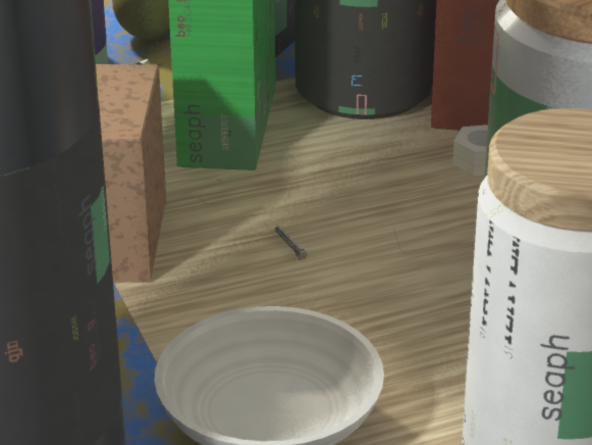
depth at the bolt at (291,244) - 0.716 meters.
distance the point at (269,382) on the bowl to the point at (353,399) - 0.037 meters.
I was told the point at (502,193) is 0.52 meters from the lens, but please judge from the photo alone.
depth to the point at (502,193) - 0.515 meters.
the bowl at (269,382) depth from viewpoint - 0.63 meters.
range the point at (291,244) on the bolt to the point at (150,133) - 0.083 meters.
